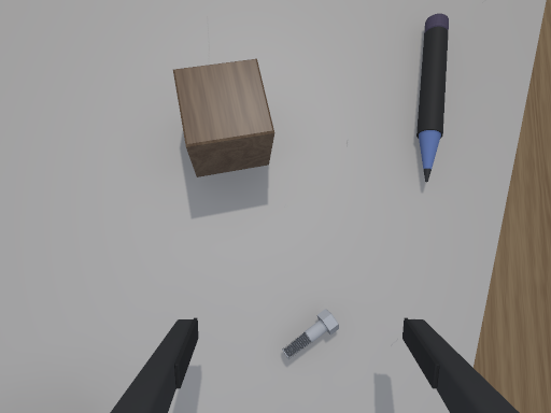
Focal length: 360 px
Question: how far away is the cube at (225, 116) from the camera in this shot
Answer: Maybe 15.2 cm.

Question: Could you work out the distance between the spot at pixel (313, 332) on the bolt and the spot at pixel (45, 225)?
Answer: Just about 13.6 cm.

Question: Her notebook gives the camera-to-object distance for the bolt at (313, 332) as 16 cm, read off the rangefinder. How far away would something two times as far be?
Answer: That comes to 32 cm.

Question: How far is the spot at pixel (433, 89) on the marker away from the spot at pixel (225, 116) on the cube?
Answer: 11.8 cm

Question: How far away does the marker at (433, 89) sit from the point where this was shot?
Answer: Depth: 19.5 cm.

